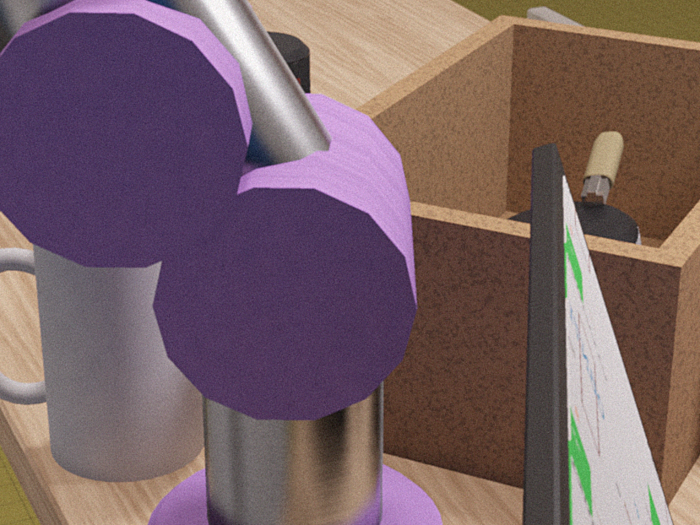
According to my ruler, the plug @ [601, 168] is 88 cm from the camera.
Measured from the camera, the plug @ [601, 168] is 88 cm away.
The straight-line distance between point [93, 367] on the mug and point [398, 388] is 14 cm.
